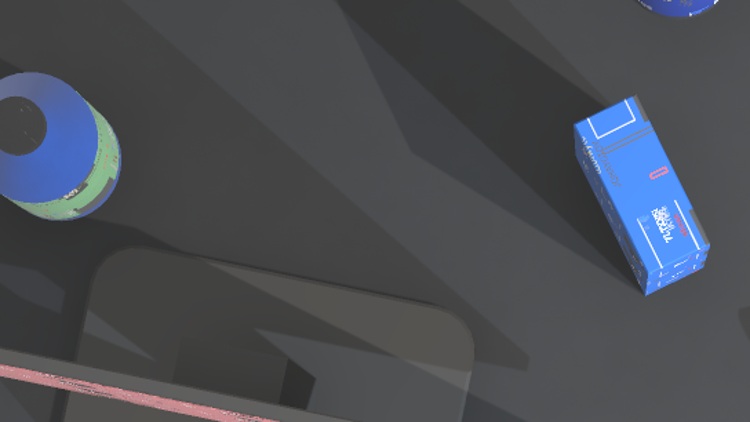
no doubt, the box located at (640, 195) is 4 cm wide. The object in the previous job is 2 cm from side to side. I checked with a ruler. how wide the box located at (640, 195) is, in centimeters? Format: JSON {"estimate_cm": 4}
